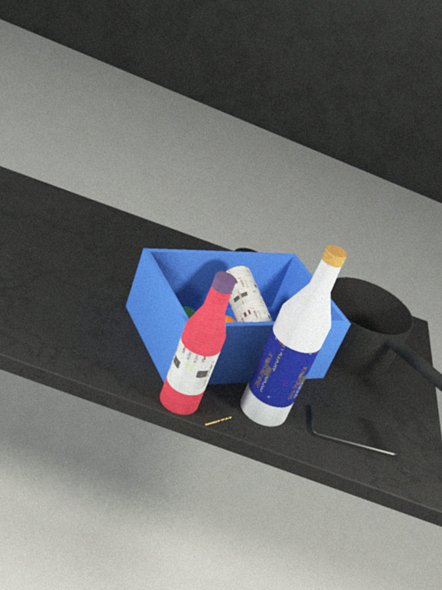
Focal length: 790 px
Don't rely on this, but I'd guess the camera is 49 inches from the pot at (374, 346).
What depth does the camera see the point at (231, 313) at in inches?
Roughly 56.4 inches.
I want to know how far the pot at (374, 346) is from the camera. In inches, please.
Roughly 53.9 inches.
